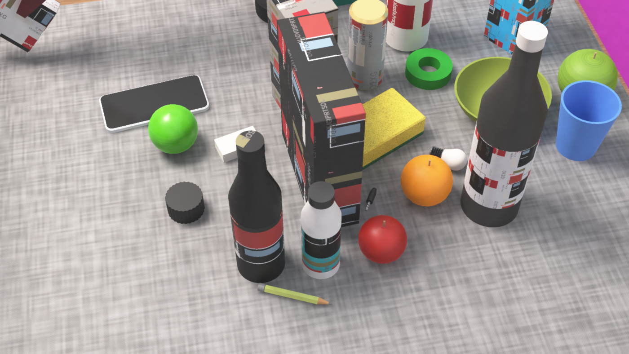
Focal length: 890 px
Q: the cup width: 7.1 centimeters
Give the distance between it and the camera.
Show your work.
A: Physical span: about 7.1 cm (your figure)
Edges: (560, 105), (606, 134)
Apparent span = sqrt((606 - 560)^2 + (134 - 105)^2) = 54 px
Distance from the camera = focal length * physical span / apparent span = 890 * 7.1 / 54 = 117.0 cm
